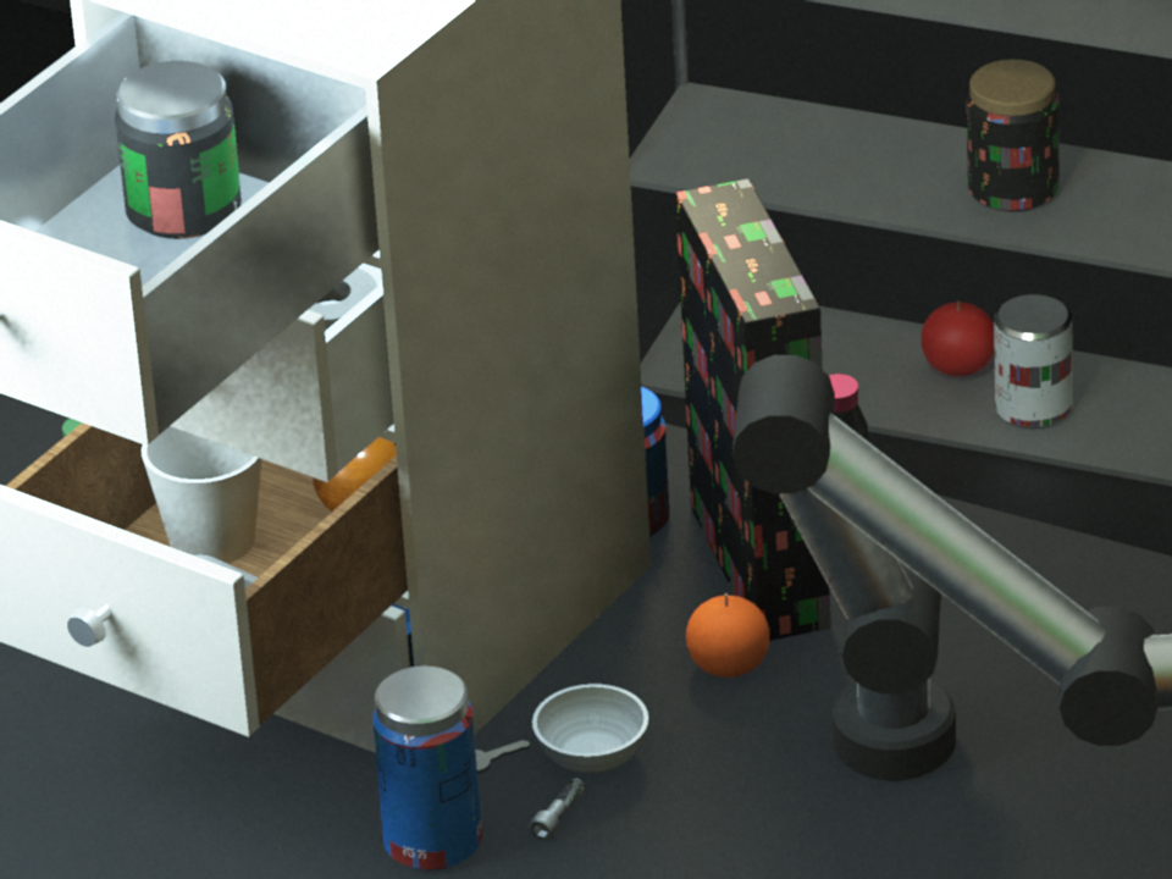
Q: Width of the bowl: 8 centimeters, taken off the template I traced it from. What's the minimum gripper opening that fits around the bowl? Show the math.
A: Real size = 8.0 cm (given)
Answer: 8.0 cm
